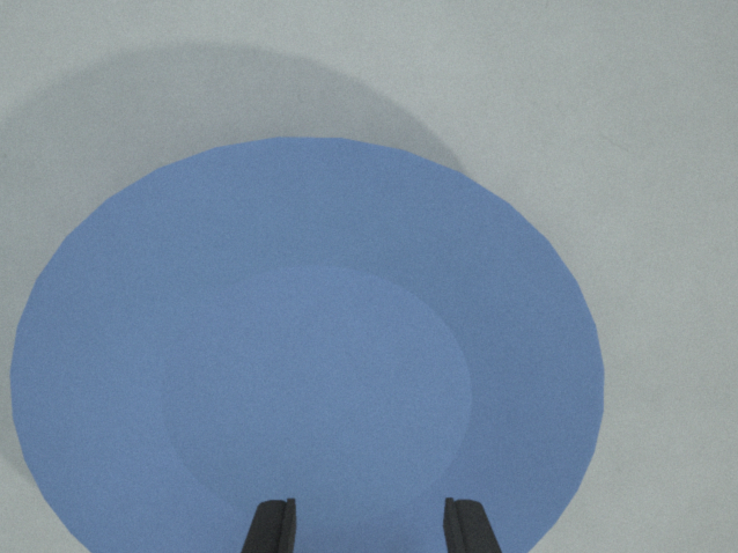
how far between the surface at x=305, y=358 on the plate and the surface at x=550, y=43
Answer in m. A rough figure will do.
0.15
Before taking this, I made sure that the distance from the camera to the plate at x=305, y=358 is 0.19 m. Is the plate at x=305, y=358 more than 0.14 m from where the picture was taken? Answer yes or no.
Yes
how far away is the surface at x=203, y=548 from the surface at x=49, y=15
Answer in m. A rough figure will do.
0.21
